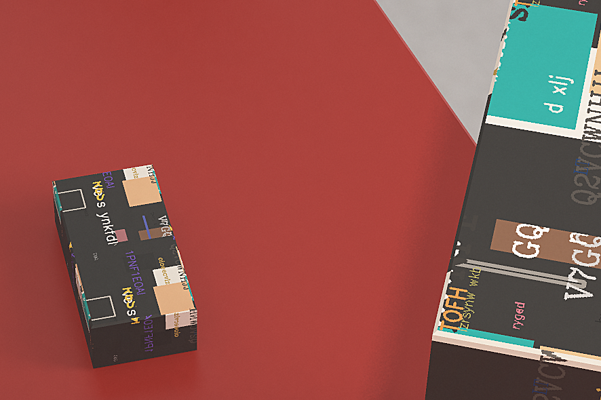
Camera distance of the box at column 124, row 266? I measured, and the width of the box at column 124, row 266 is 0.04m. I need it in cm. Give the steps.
Physical span ~ 4.0 cm (given)
Edge pixels: (70, 279), (178, 251)
Span in pixels = sqrt((178 - 70)**2 + (279 - 251)**2) = 112 px
Focal length ~ 2300 px
Distance from the camera = focal length * physical span / span in pixels = 2300 * 4.0 / 112 = 82.1 cm
